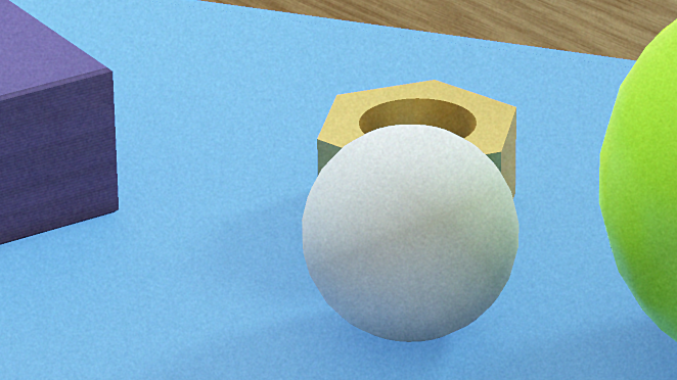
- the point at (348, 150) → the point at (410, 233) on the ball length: 25 millimeters
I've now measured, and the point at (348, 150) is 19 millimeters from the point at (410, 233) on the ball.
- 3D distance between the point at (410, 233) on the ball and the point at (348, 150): 19 millimeters
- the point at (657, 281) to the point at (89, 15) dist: 179 millimeters
